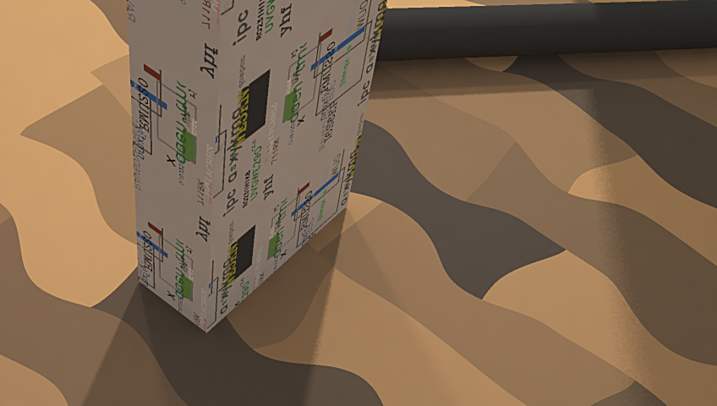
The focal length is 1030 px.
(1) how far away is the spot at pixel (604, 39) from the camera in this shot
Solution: It's about 516 millimeters away.
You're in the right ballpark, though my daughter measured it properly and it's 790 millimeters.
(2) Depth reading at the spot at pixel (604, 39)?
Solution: The camera is 790 millimeters from the spot at pixel (604, 39).
